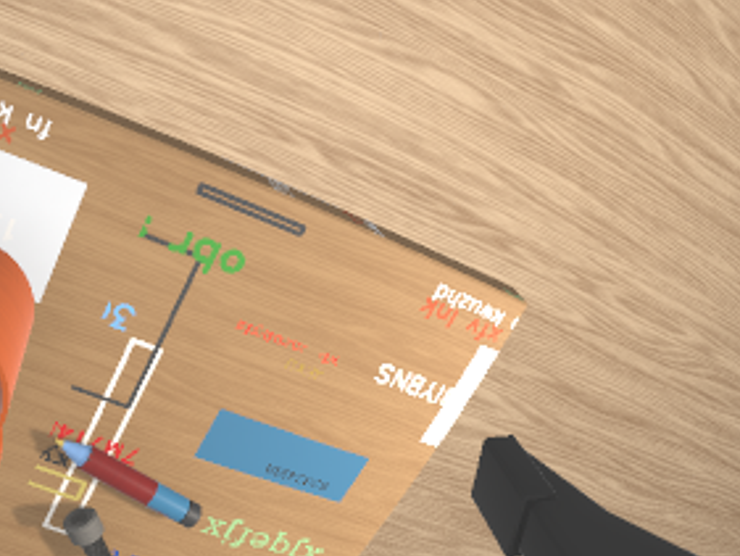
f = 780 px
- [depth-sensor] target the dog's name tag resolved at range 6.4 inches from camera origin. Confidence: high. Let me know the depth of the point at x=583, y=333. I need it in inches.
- 64.3 inches.
